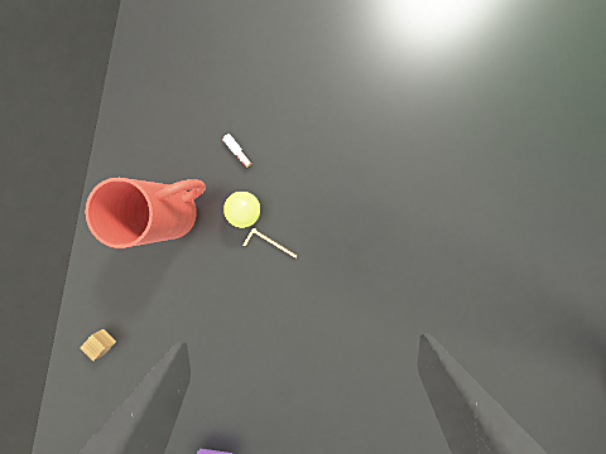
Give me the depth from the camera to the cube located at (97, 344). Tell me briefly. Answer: Depth: 440 mm.
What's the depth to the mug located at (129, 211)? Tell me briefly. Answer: Roughly 413 mm.
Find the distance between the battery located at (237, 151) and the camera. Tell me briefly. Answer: Roughly 424 mm.
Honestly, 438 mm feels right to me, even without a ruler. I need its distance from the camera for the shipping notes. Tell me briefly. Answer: Approximately 424 mm.
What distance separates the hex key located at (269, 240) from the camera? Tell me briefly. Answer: The hex key located at (269, 240) sits about 432 mm away.
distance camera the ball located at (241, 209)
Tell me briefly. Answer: The camera is 396 mm from the ball located at (241, 209).
